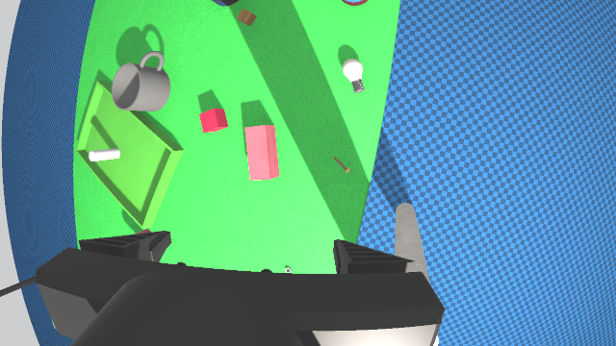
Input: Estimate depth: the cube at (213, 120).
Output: Approx. 0.485 meters.
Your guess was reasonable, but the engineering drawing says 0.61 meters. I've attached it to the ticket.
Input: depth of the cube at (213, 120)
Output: 0.61 meters.
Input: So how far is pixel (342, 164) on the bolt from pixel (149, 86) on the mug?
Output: Approx. 0.466 meters.
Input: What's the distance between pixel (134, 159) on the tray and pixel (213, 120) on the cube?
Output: Approx. 0.315 meters.
